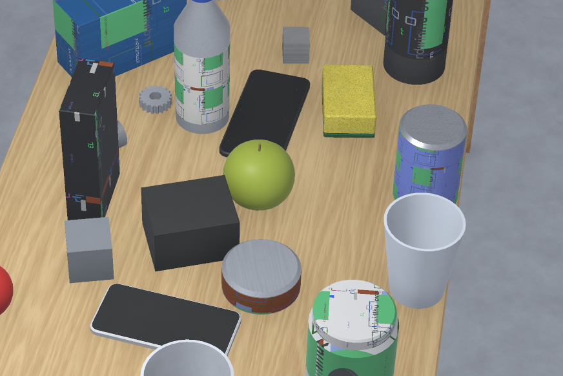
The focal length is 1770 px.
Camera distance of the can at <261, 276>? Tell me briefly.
Maybe 1.88 m.
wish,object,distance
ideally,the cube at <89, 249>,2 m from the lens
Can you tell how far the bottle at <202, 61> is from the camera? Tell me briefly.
Maybe 2.01 m.
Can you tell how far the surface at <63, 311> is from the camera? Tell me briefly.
Looks like 1.88 m.
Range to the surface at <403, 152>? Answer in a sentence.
Its depth is about 1.95 m.
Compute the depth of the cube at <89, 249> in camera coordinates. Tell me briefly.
About 1.88 m from the camera.
